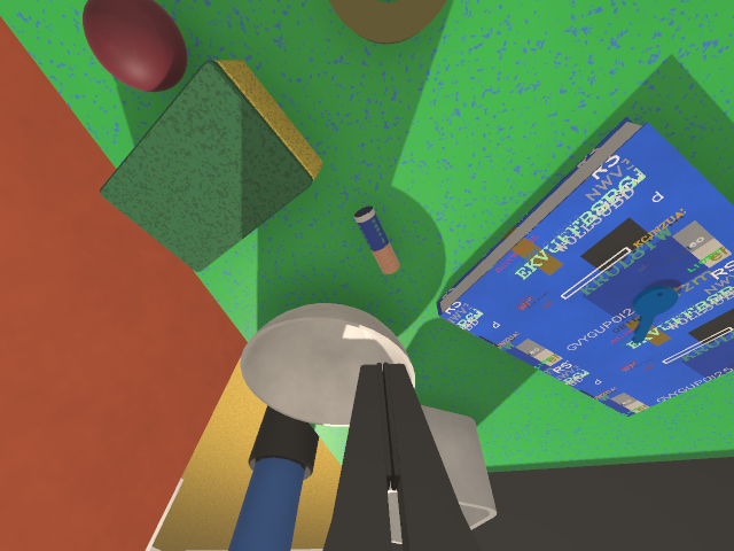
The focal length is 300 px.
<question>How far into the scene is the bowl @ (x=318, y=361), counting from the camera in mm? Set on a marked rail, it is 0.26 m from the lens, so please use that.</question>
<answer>260</answer>
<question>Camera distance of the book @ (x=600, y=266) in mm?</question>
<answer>179</answer>
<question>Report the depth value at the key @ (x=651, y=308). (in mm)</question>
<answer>190</answer>
